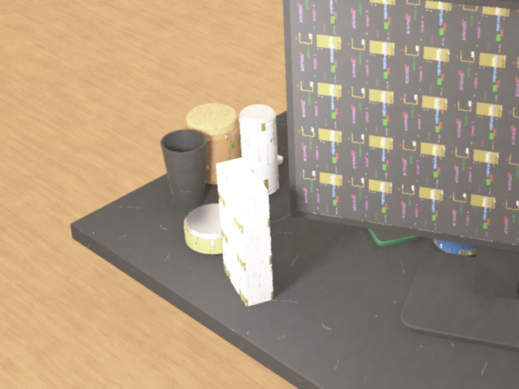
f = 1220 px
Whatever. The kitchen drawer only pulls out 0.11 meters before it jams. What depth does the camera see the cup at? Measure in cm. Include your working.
Actual span ≈ 11.7 cm
Edge pixels: (183, 129), (183, 207)
Span in the image = 207 - 129 = 78 px
Depth = focal length · actual span / span in the image = 1220 · 11.7 / 78 = 183.0 cm
